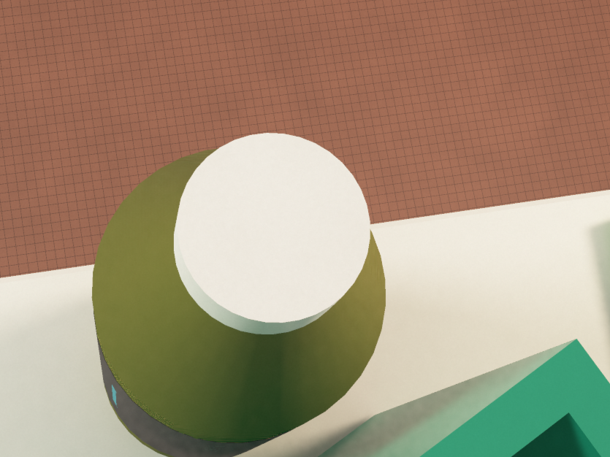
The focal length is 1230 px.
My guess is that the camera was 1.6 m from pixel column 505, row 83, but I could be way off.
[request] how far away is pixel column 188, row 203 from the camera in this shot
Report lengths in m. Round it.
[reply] 0.19 m
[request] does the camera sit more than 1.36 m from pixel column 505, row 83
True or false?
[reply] False
